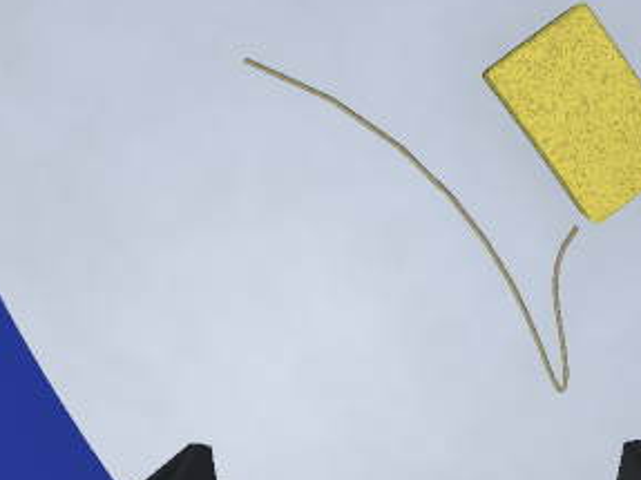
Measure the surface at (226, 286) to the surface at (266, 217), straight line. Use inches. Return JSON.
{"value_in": 2.1}
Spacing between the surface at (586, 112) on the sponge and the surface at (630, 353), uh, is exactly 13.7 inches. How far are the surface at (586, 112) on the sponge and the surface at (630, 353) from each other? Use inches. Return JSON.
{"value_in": 13.7}
